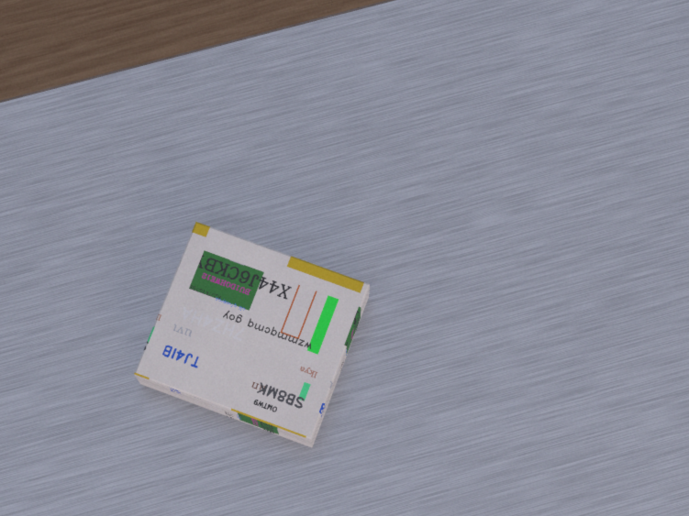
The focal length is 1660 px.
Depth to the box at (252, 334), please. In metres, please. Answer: Roughly 0.746 metres from the viewpoint.
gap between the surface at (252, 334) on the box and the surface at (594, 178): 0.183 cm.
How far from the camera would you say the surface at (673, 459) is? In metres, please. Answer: Around 0.762 metres.
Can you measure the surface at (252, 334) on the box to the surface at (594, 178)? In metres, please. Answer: 0.183 cm can't be right. It looks like about 0.183 metres.
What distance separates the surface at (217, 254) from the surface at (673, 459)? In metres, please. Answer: Straight line: 0.228 metres.
